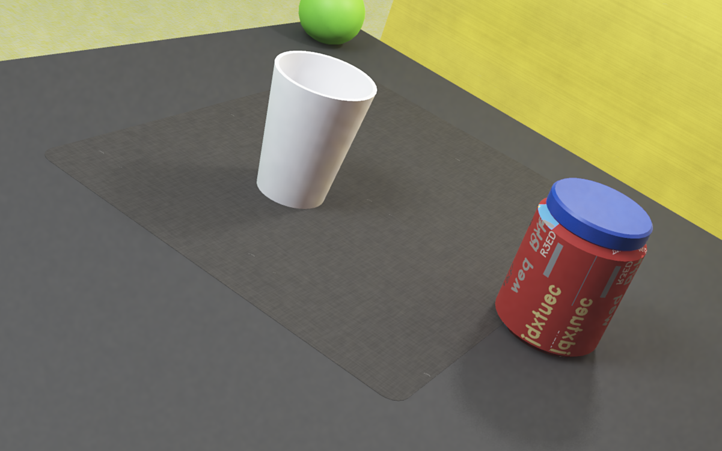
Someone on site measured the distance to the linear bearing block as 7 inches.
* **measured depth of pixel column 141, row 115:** 36 inches.
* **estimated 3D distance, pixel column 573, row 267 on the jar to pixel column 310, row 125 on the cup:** 9 inches.
